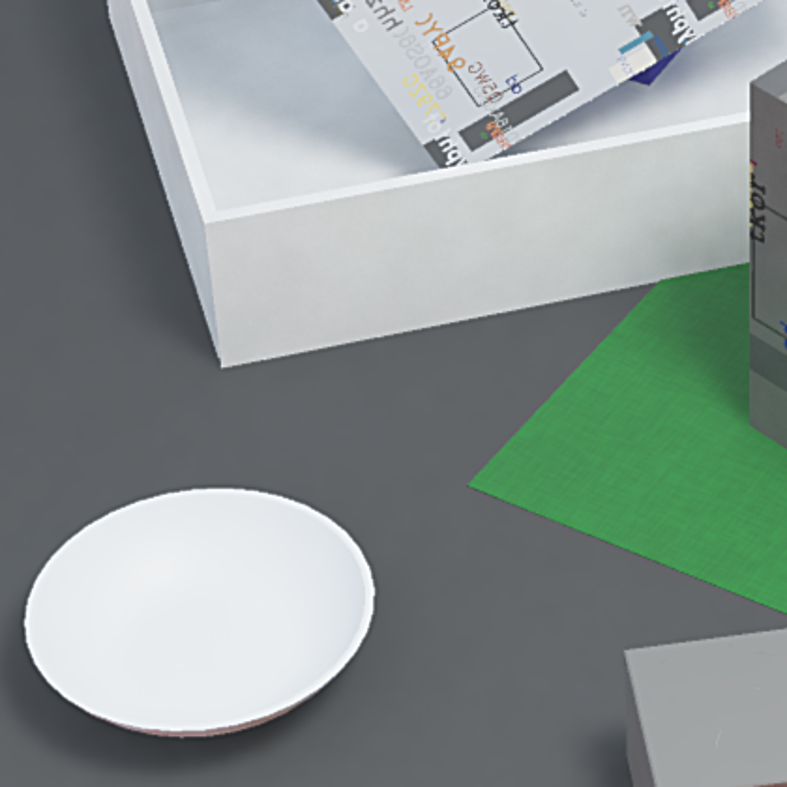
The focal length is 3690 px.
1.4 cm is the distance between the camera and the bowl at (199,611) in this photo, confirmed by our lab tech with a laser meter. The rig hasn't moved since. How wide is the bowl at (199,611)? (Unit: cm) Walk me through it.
1.4 cm can't be right, so I'll go by the picture.
Distance ≈ 136.0 cm
Edge pixels: (27, 612), (371, 612)
Size in pixels = 371 − 27 = 344 px
True size = distance × size in pixels ÷ focal length = 136.0 × 344 ÷ 3690 = 12.7 cm
